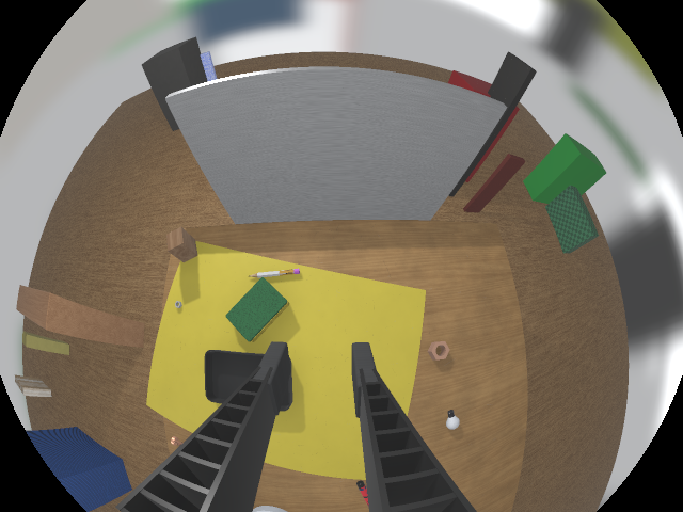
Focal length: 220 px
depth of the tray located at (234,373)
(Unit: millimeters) Depth: 313 mm.
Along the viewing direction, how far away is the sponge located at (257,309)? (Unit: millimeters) It's 336 mm away.
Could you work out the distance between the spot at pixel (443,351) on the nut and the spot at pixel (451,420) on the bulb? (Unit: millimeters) It comes to 134 mm.
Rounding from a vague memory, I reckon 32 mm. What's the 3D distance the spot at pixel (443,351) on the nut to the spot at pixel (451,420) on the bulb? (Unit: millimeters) It comes to 134 mm.
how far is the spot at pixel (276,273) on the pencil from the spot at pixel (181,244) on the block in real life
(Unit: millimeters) My estimate is 190 mm.
